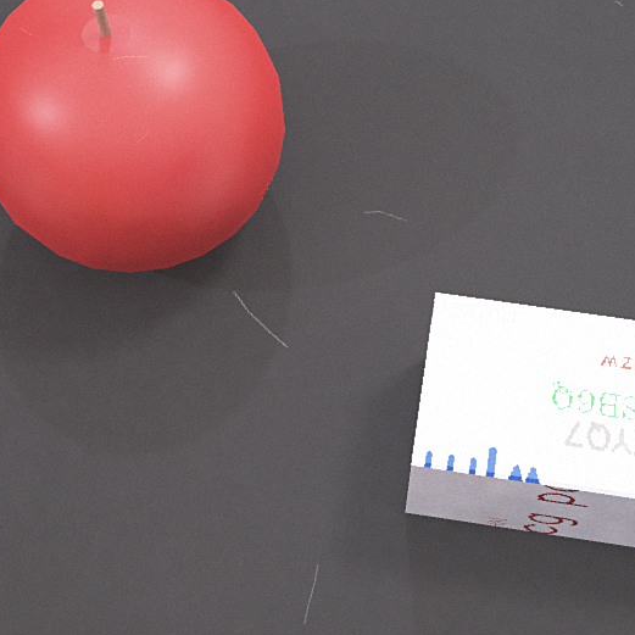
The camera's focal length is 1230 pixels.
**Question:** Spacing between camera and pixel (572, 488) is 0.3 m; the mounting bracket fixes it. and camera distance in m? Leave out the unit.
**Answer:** 0.3

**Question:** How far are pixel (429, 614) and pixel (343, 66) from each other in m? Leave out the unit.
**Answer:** 0.181

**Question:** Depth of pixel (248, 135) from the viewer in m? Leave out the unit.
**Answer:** 0.328

